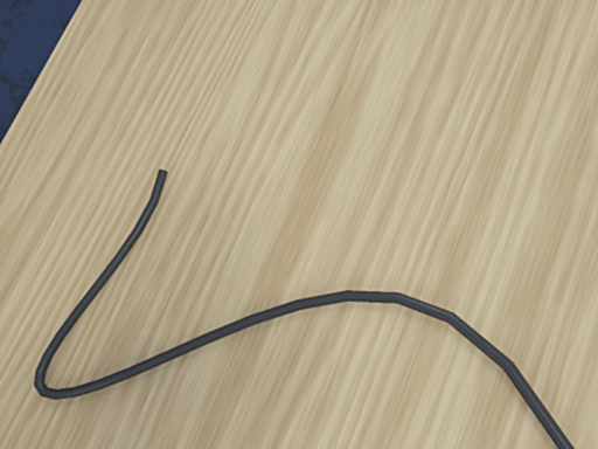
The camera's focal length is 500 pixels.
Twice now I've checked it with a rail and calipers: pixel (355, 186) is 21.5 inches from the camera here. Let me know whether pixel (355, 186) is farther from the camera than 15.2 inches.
yes
